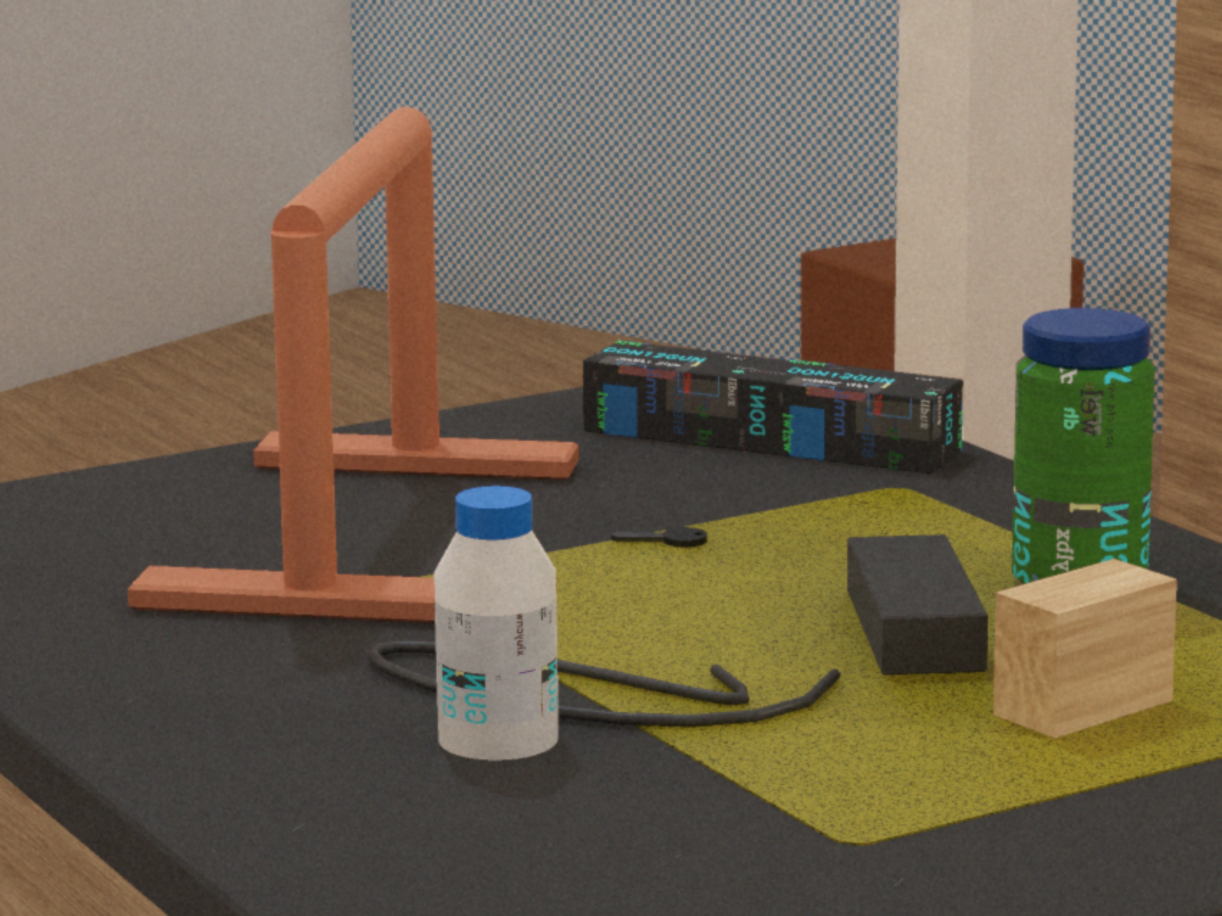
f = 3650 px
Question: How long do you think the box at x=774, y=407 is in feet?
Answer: Around 0.6 feet.

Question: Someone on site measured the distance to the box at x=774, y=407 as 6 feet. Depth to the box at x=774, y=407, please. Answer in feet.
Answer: 6 feet.

